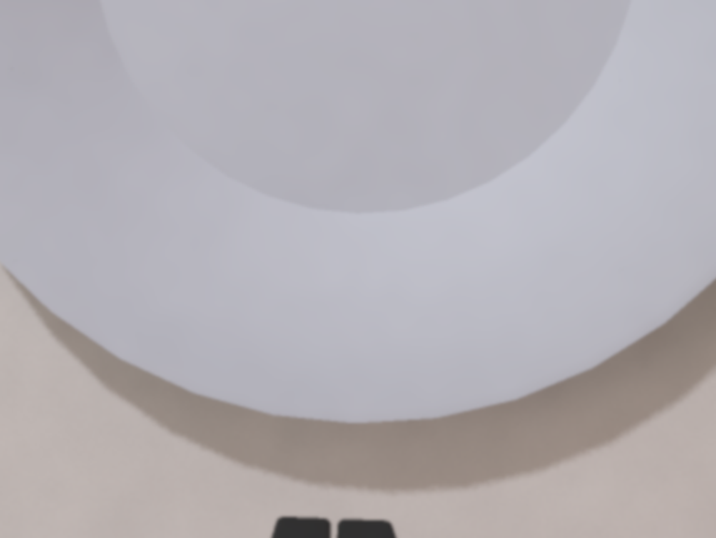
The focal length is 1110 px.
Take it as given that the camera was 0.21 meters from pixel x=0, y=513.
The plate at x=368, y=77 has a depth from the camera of 0.191 meters.
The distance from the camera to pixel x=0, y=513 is 0.21 meters.
